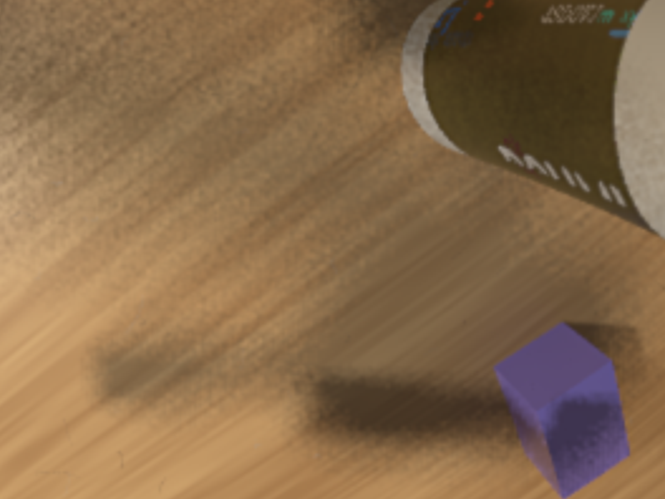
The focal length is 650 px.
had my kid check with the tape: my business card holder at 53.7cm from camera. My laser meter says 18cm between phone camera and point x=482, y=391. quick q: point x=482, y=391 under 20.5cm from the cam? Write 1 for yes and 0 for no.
1
